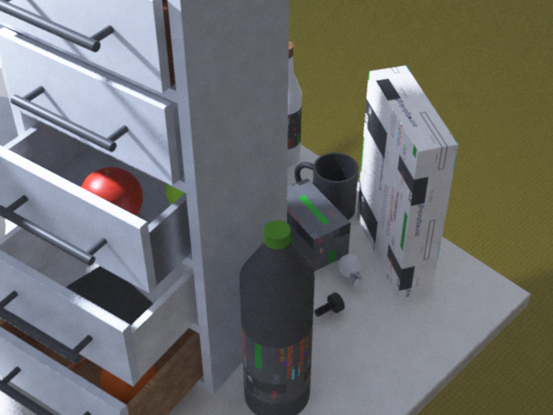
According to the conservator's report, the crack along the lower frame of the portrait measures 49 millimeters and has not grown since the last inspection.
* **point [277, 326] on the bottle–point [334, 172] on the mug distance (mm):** 465
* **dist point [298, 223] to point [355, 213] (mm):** 152
